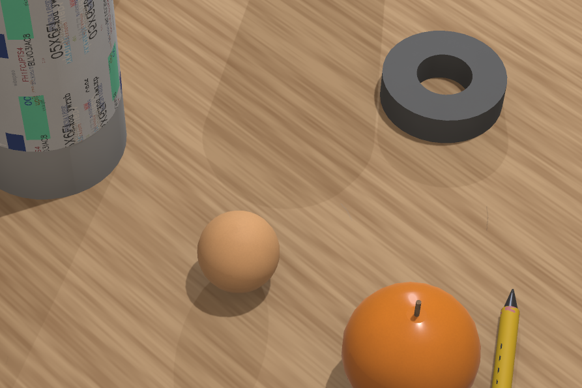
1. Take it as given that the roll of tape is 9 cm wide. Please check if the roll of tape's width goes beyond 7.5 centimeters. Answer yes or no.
Yes
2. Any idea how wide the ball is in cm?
5.3
